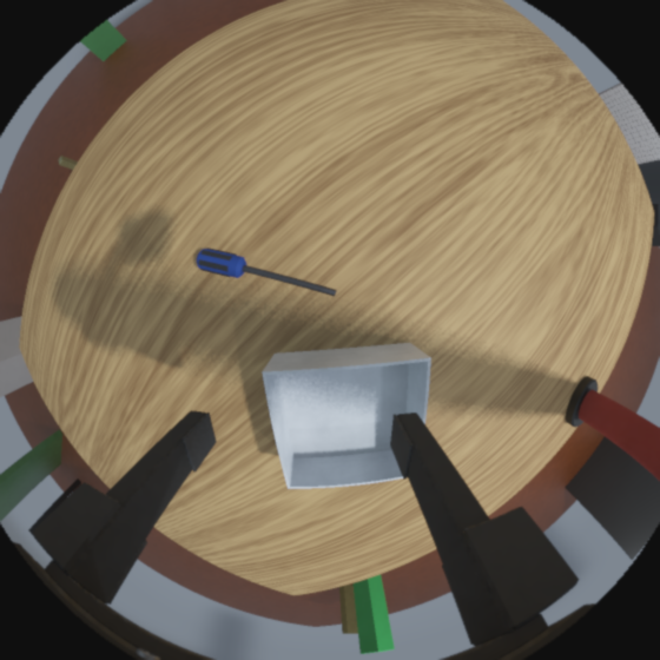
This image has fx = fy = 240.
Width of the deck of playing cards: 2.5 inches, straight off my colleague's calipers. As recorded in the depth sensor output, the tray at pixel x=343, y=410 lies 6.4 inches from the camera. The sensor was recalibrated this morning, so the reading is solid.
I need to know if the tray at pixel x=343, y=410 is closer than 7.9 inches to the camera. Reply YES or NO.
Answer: YES.
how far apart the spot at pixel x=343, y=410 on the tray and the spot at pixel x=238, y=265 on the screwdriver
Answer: 4.7 inches.
